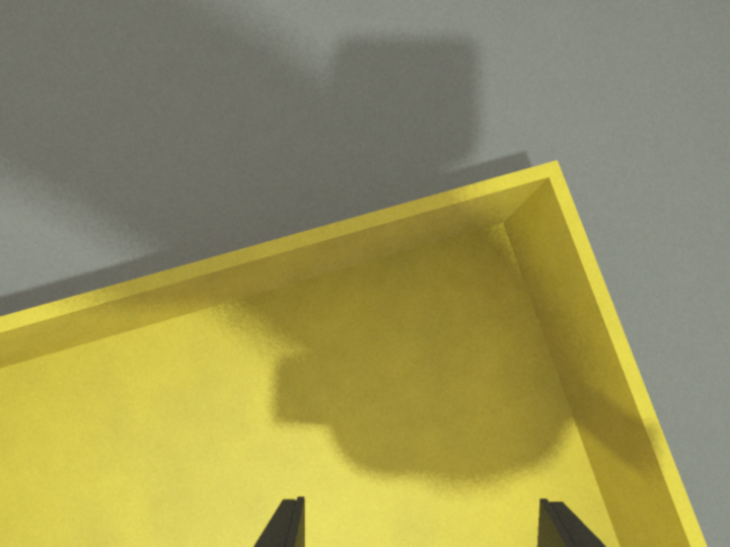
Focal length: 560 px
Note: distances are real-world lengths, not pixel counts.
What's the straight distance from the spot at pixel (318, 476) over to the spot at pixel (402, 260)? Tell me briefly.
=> 95 millimeters
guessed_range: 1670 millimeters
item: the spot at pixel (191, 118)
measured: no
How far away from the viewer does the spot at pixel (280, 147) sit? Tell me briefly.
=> Maybe 252 millimeters.
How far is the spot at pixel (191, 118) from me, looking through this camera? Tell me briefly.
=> Close to 253 millimeters.
